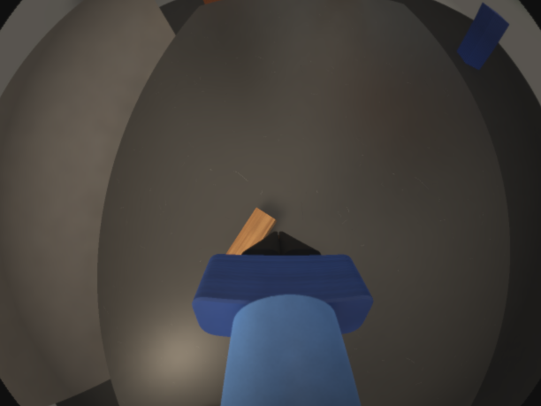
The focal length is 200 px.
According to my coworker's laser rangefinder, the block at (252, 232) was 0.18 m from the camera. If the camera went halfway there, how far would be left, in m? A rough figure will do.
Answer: That comes to 0.09 m.
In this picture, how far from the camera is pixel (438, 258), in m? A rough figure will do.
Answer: Depth: 0.15 m.
